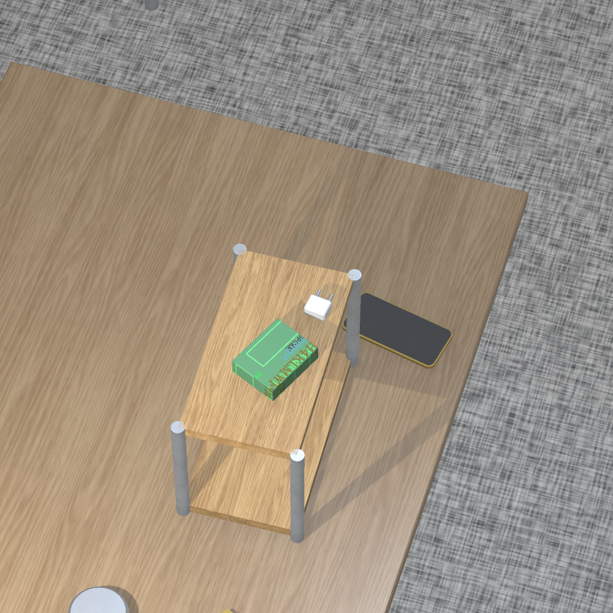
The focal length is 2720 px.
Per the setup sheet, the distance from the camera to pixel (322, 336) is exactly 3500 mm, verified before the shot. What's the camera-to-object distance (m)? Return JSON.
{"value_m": 3.5}
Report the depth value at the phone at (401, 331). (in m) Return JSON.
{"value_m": 3.75}
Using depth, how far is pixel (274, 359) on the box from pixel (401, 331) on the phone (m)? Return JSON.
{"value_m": 0.34}
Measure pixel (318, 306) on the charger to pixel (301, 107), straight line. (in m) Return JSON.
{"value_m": 1.38}
